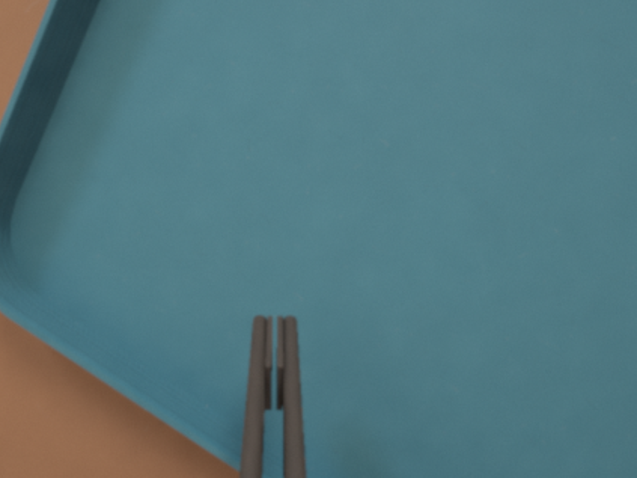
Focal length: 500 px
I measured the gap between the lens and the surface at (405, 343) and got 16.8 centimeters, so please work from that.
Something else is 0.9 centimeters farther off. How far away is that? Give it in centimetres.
17.7 centimeters

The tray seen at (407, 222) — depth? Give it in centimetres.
16.5 centimeters

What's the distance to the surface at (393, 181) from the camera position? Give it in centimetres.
16.4 centimeters

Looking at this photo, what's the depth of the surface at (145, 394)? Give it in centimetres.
16.5 centimeters

